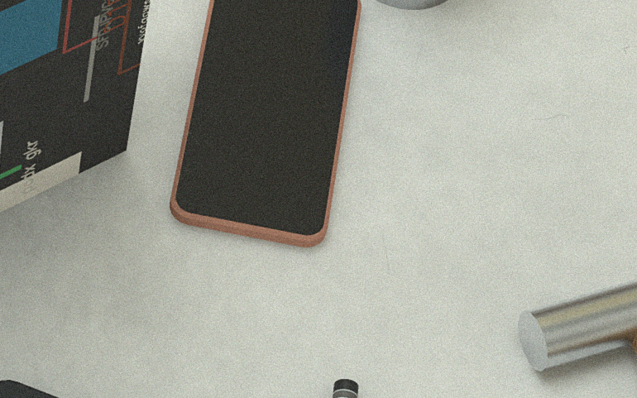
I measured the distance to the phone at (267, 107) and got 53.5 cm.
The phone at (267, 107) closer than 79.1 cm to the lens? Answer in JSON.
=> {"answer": true}
